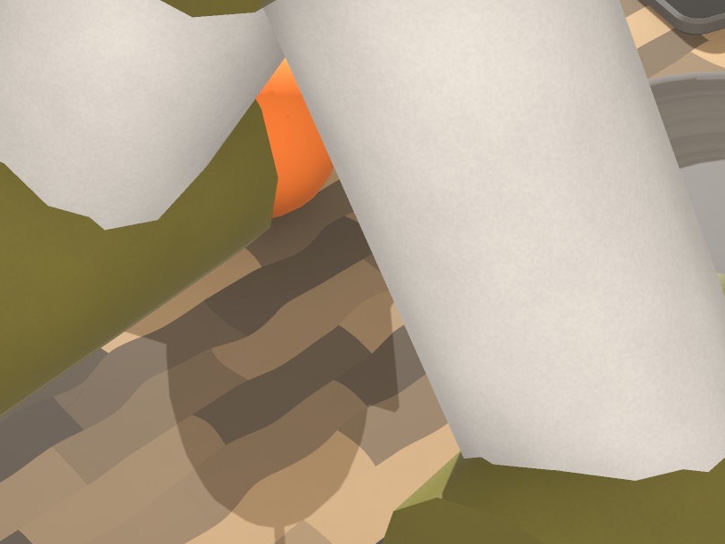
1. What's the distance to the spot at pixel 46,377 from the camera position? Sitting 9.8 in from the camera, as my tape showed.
9.8 in
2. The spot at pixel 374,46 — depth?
7.8 in
